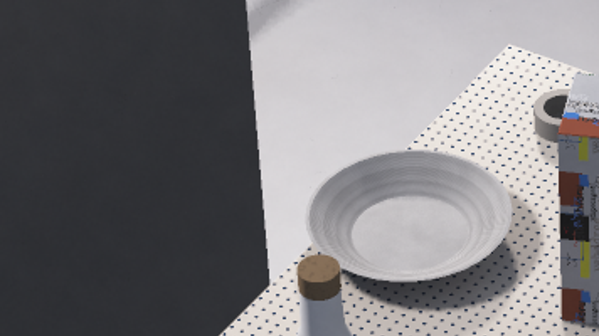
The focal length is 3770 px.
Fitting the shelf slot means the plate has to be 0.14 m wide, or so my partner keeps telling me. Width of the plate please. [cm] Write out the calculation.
Distance from the camera ≈ 298.8 cm
Endpoints: (307, 215), (510, 215)
Apparent size = 510 - 307 = 203 px
Physical size = distance from the camera * apparent size / focal length = 298.8 * 203 / 3770 = 16.1 cm
